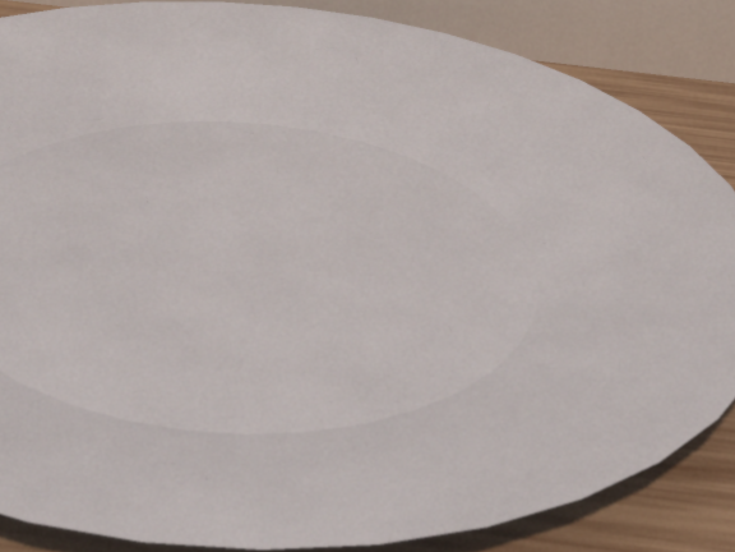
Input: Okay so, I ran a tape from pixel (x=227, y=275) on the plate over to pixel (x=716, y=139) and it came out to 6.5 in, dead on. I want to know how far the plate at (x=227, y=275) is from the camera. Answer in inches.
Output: roughly 20.5 in
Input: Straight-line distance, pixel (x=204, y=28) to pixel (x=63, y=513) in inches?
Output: roughly 9.2 in
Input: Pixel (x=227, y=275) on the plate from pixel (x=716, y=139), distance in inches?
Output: 6.5 in
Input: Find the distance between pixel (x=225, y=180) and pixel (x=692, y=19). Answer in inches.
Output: roughly 6.3 in
